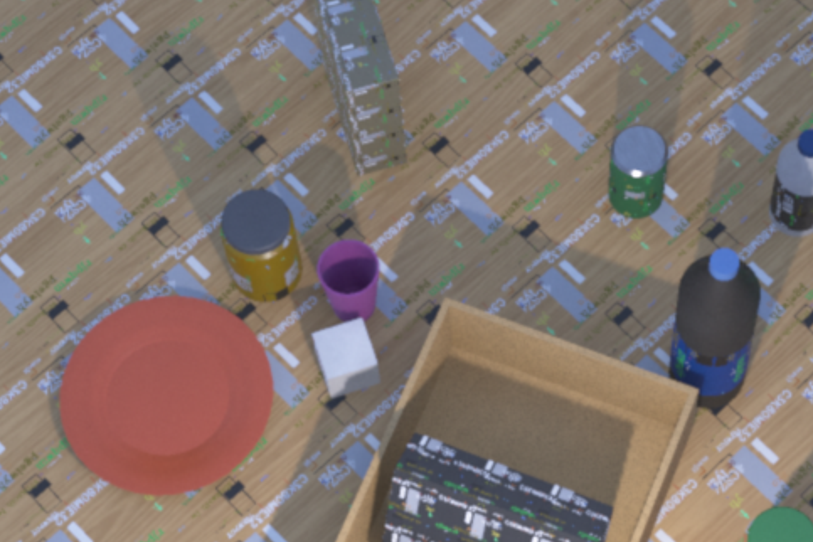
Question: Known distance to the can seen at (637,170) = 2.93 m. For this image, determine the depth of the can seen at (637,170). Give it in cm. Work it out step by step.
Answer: Distance from the camera ≈ 293.0 cm (given)
There's nothing to calculate: the depth is 293.0 cm.
